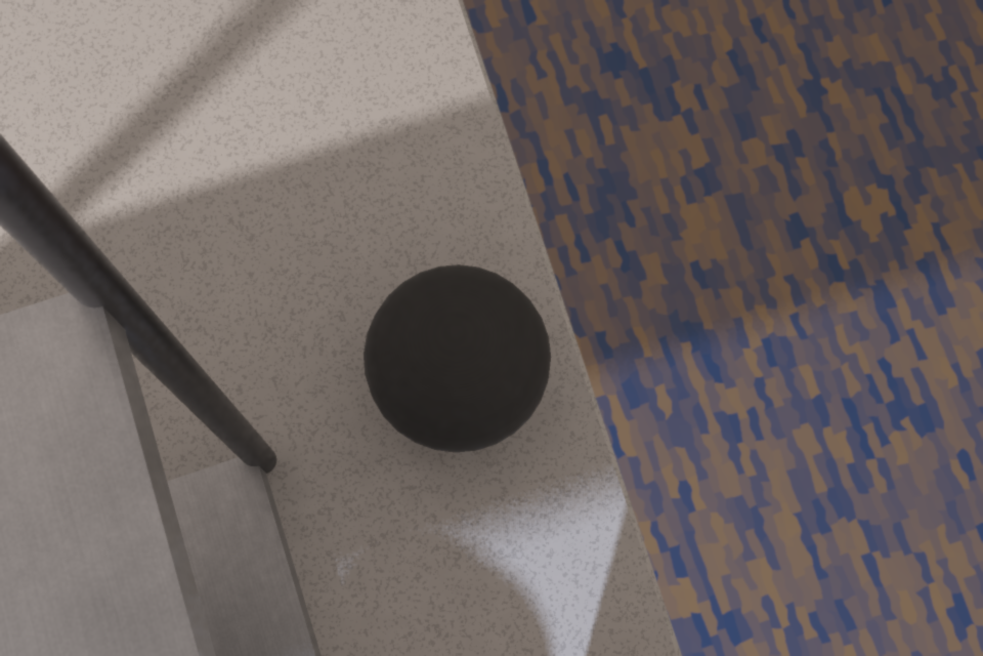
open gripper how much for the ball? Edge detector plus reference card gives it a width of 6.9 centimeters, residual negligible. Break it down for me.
Actual size = 6.9 cm (from the question)
So the width is 6.9 cm.
